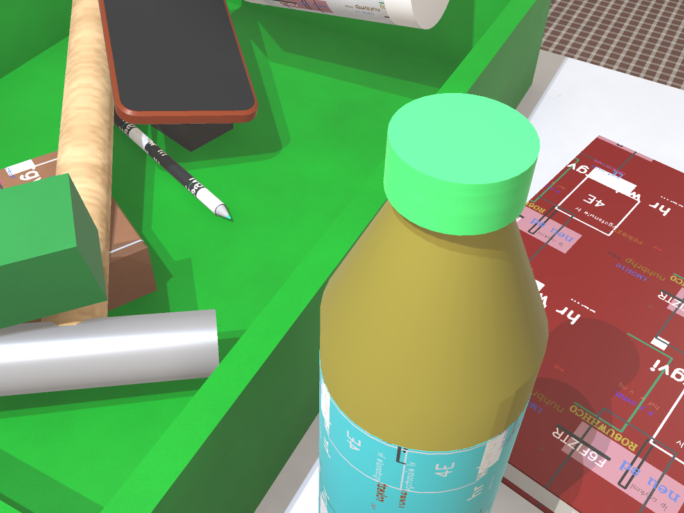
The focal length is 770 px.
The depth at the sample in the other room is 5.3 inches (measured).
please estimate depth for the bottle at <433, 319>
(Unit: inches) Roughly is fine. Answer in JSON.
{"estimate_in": 6}
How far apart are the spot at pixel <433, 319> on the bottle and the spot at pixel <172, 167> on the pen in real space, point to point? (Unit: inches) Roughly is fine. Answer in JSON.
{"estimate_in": 11}
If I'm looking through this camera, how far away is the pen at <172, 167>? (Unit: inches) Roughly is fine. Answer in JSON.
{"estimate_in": 16}
